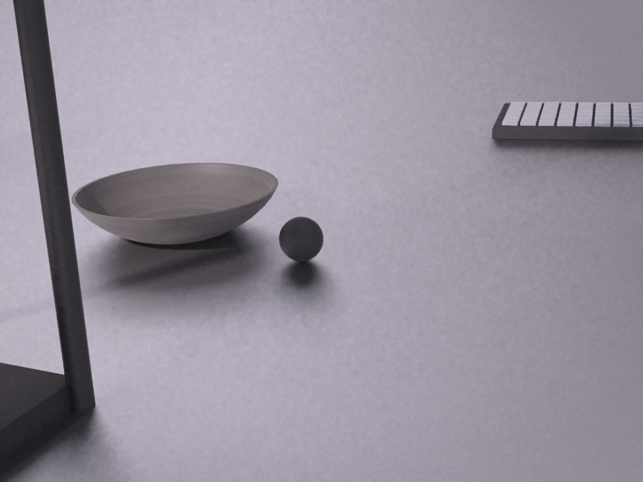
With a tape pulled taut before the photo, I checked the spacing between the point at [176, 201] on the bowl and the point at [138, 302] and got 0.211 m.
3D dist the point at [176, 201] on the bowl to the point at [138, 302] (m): 0.211
